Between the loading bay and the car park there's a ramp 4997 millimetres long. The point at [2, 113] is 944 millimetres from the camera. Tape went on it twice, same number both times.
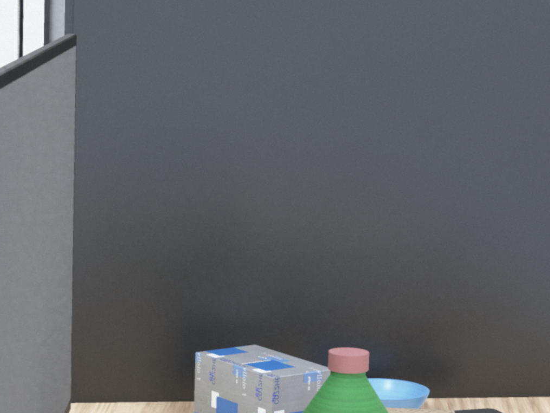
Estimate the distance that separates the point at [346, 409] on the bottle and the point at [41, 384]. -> 182 millimetres
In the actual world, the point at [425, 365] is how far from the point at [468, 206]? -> 139 millimetres
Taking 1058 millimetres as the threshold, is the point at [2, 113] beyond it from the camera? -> no
